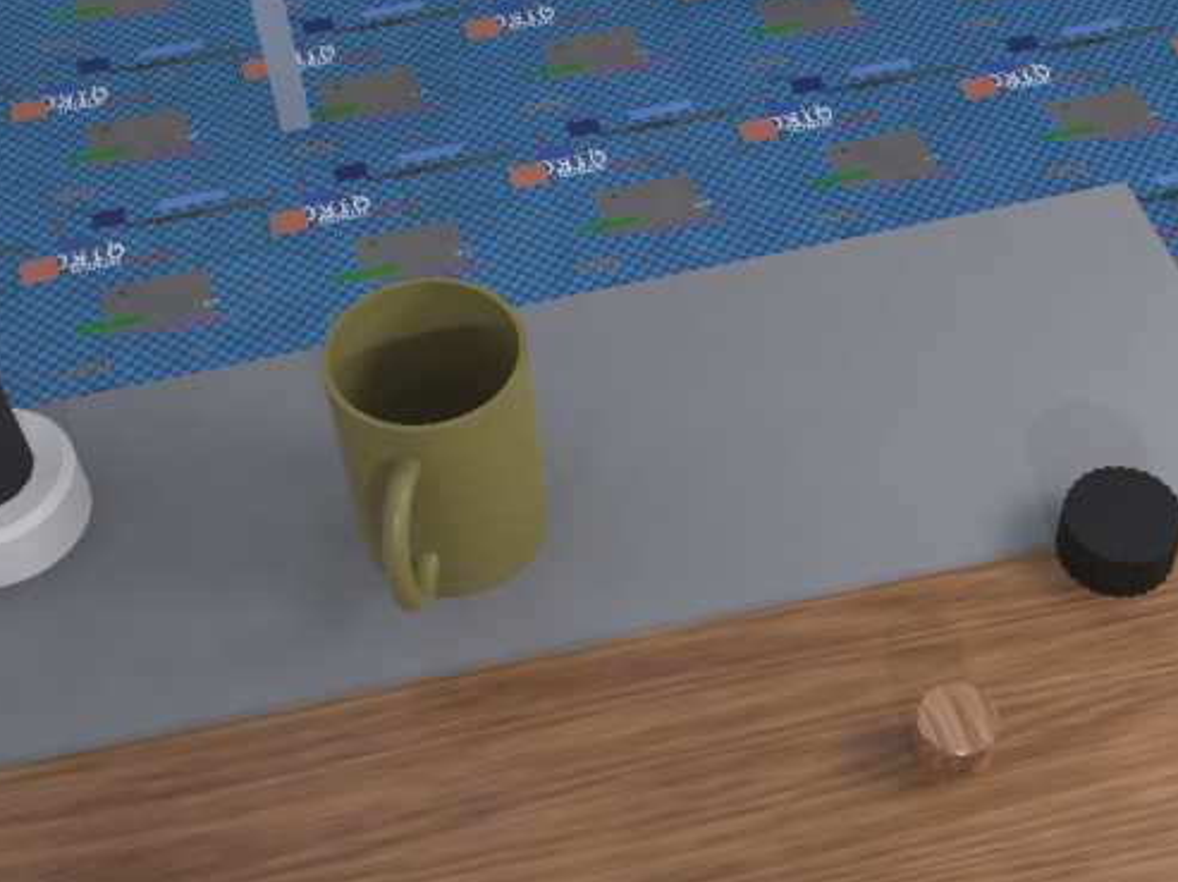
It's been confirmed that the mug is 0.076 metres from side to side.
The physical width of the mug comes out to 0.076 metres.
